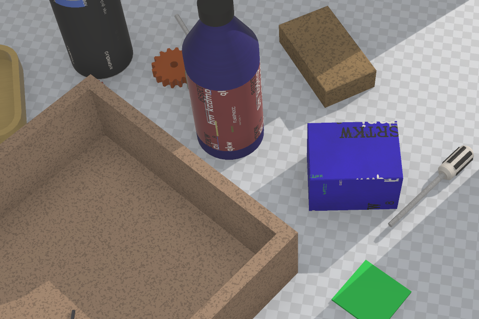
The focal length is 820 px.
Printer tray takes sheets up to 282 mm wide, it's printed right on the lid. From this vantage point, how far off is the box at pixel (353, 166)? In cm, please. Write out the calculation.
Actual size ≈ 8.5 cm
Edges: (307, 167), (401, 164)
Size in the image = √((401 − 307)² + (167 − 164)²) = 94 px
Distance = focal length × actual size / size in the image = 820 × 8.5 / 94 = 74.1 cm
